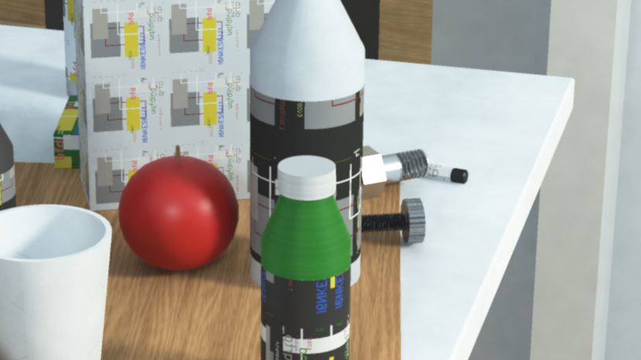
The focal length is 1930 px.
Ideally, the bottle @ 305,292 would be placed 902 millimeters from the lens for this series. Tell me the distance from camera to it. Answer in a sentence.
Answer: I'd estimate 999 millimeters.
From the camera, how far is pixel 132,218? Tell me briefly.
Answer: 1166 millimeters or so.
